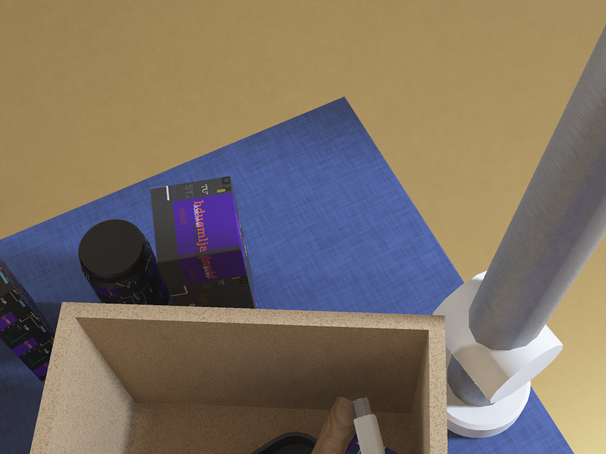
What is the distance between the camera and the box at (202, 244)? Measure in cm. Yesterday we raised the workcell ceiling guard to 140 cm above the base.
72.9
